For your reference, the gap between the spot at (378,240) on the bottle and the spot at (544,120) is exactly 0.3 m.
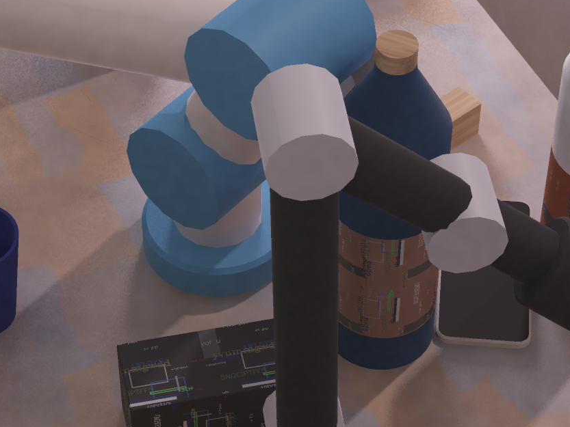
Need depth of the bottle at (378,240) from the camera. 1.2 m
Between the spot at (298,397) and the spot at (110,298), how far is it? 0.3 m
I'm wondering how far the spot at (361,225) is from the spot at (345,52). 0.1 m
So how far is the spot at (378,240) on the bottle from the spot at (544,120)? 0.3 m
